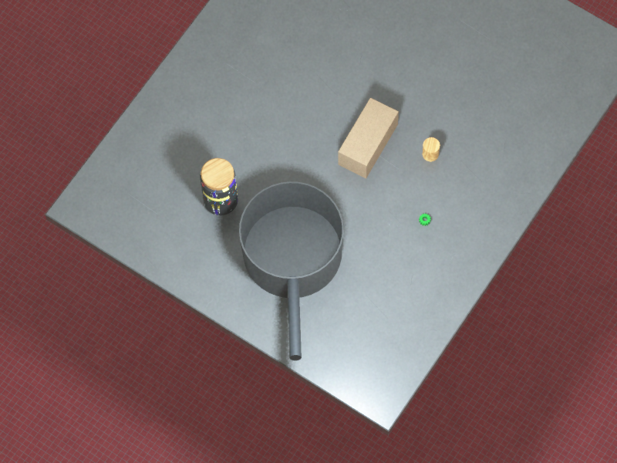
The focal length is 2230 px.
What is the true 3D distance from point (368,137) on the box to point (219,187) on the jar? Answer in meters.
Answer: About 0.33 metres
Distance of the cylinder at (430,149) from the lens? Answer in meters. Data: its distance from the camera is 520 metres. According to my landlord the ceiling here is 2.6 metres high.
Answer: 520 metres can't be right. It looks like about 4.4 metres.
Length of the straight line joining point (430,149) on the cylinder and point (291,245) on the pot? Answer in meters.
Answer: About 0.33 metres
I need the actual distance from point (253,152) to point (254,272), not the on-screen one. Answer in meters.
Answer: About 0.29 metres
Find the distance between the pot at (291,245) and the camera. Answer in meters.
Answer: About 4.37 metres
